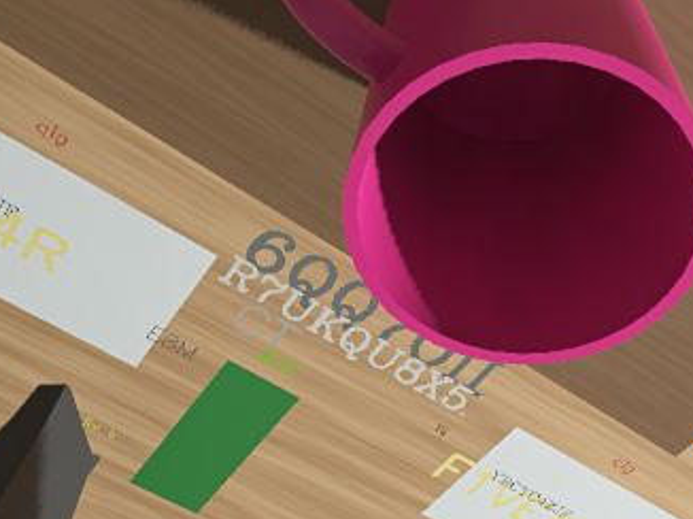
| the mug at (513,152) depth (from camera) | 270 millimeters. |
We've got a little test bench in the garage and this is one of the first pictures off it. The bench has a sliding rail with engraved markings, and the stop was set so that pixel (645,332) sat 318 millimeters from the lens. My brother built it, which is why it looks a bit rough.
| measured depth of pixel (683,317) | 312 millimeters. |
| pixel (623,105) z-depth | 246 millimeters. |
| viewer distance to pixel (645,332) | 318 millimeters. |
